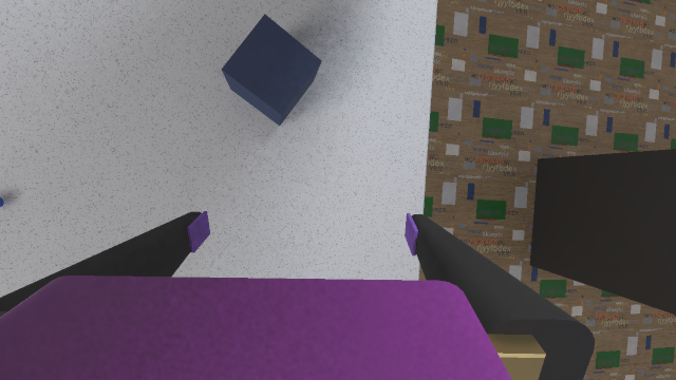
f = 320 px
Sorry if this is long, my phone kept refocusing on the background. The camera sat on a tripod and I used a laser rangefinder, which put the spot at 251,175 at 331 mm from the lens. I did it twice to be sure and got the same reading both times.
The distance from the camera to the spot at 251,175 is 331 mm.
